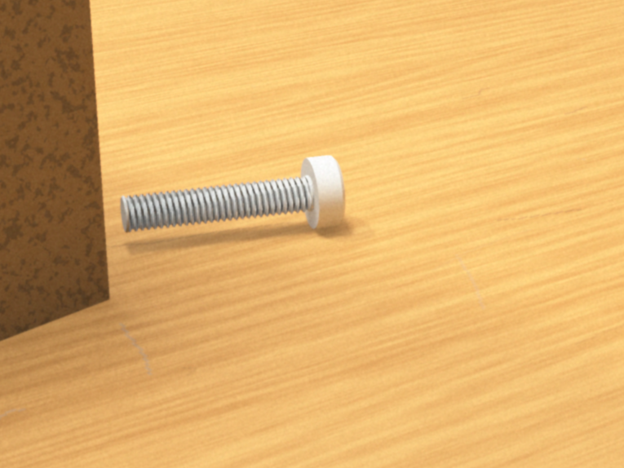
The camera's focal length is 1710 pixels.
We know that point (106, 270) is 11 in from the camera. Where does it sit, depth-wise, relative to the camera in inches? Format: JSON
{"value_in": 11}
